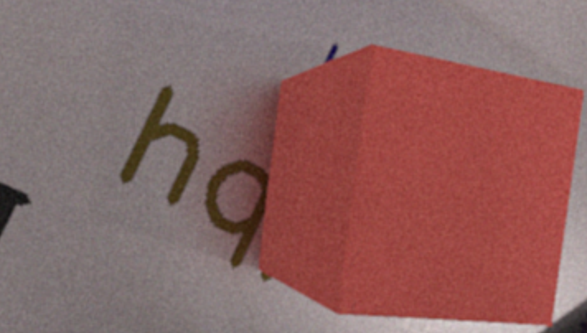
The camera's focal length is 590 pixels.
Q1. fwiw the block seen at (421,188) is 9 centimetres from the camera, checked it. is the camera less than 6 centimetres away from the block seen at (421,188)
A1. No

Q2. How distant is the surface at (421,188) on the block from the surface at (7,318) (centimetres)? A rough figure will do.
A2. Roughly 8 centimetres

